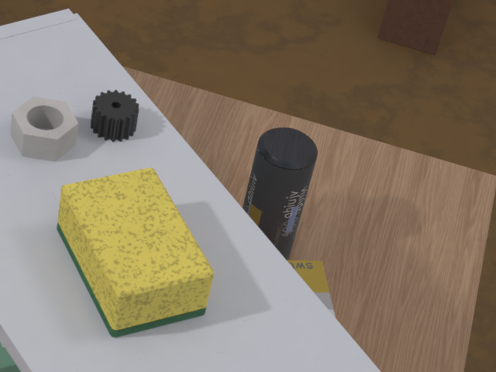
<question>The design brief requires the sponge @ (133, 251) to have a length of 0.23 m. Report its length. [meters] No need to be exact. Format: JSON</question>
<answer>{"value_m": 0.1}</answer>
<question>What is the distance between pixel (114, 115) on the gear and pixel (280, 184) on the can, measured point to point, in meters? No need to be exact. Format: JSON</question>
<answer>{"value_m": 0.3}</answer>
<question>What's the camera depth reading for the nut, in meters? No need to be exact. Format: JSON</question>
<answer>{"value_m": 0.94}</answer>
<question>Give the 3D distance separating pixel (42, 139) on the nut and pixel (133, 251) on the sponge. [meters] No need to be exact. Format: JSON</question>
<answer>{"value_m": 0.13}</answer>
